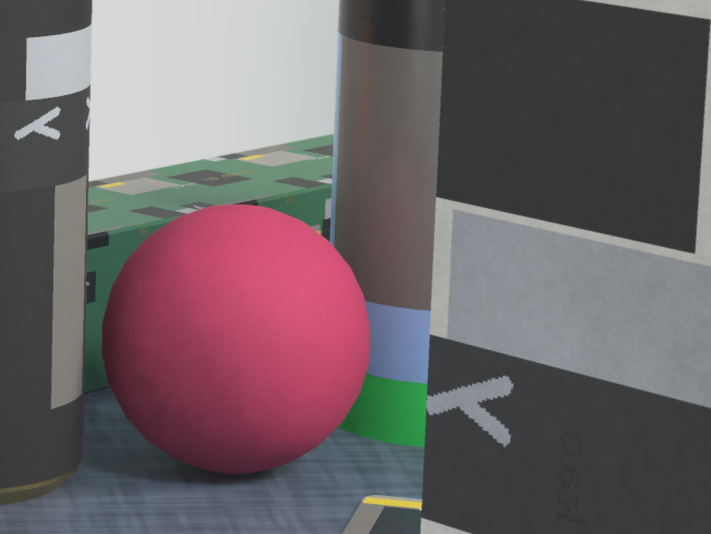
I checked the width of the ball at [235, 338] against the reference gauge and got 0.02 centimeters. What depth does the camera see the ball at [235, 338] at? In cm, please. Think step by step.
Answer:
0.02 centimeters can't be right, so I'll go by the picture.
True size ≈ 5.7 cm
Edges: (102, 339), (369, 339)
Size in pixels = 369 − 102 = 267 px
Focal length ≈ 3100 px
Distance from the camera = focal length × true size / size in pixels = 3100 × 5.7 / 267 = 66.2 cm
